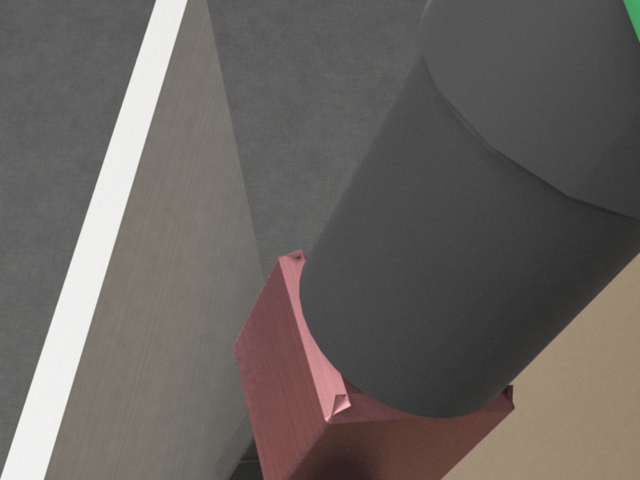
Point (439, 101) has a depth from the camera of 0.138 m.
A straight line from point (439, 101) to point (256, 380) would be 0.106 m long.
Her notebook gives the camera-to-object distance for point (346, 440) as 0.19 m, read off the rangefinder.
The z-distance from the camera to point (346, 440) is 0.19 m.
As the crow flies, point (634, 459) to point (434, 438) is 0.503 m.
